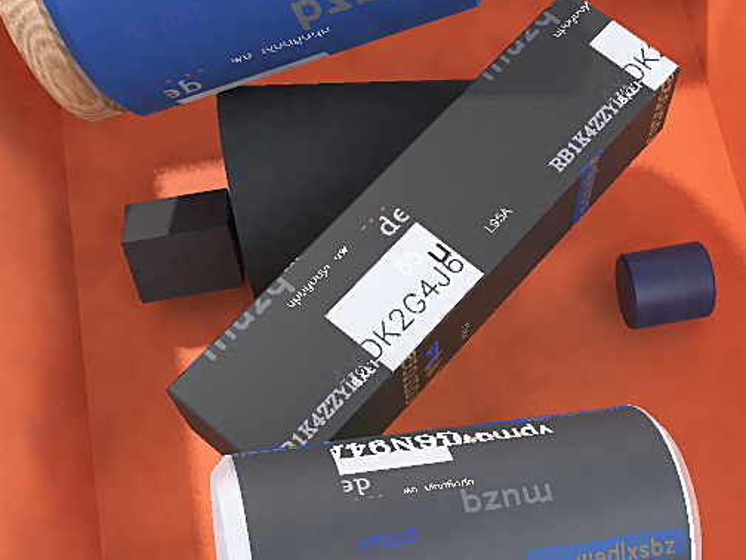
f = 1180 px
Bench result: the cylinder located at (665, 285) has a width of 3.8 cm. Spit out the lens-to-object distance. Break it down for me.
Physical span ≈ 3.8 cm, as given
Opposite edges: (618, 293), (714, 276)
Span in pixels = sqrt((714 - 618)^2 + (293 - 276)^2) = 97 px
Depth = focal length * physical span / span in pixels = 1180 * 3.8 / 97 = 46.2 cm
